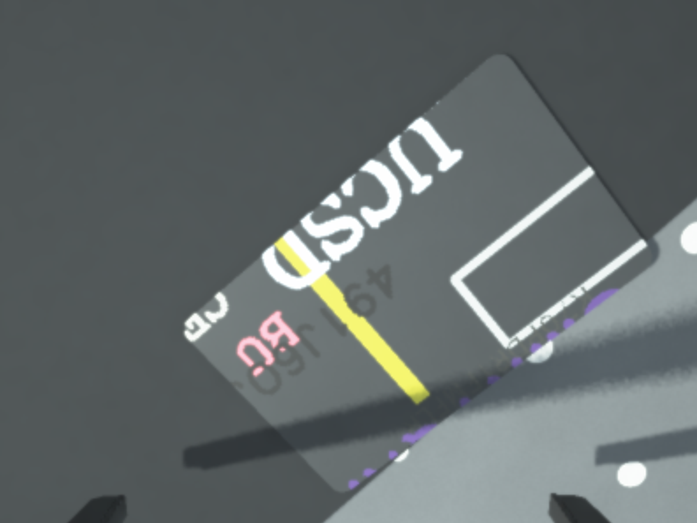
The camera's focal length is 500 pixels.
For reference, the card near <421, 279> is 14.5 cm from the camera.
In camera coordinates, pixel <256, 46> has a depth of 13.4 cm.
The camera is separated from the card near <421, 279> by 14.5 cm.
